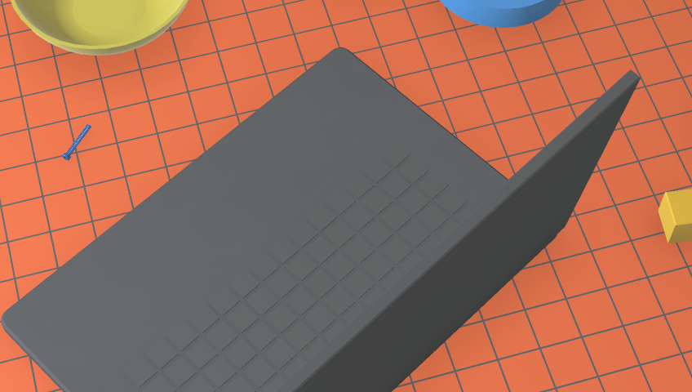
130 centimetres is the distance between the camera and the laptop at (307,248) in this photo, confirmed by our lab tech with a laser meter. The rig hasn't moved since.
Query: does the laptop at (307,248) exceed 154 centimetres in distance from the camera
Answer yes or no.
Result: No.
